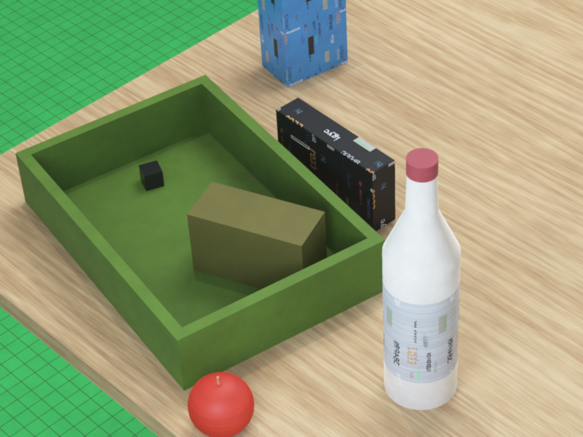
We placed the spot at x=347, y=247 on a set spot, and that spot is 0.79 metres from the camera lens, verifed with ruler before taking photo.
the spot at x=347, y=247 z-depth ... 0.79 metres
